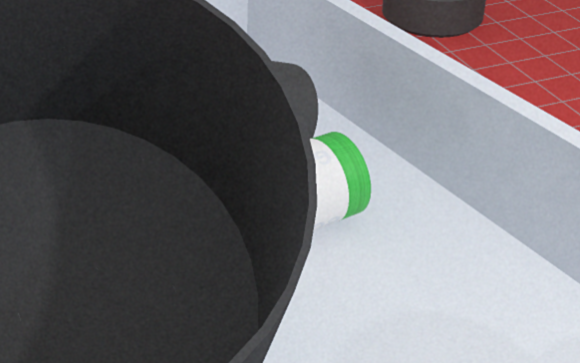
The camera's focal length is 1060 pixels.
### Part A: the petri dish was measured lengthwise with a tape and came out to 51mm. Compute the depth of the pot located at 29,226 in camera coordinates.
Roughly 476mm

